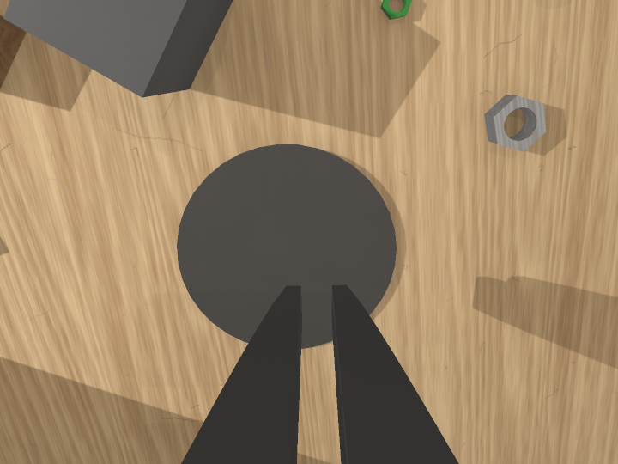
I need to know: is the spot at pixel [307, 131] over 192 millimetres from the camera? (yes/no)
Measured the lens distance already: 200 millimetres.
yes
